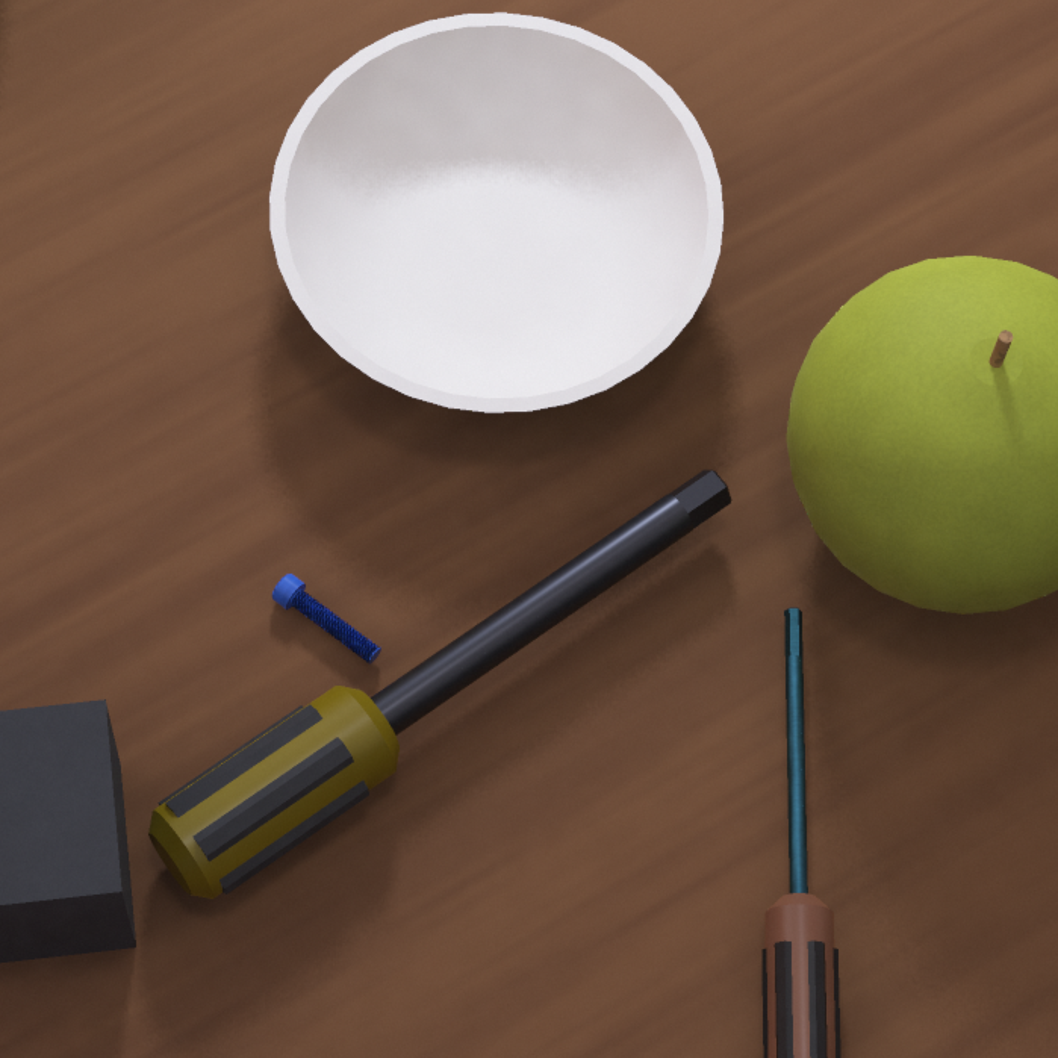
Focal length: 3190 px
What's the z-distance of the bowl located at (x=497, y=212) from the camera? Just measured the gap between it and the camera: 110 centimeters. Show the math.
Distance = 110.0 cm (as stated)
There's nothing to calculate: the depth is 110.0 cm.
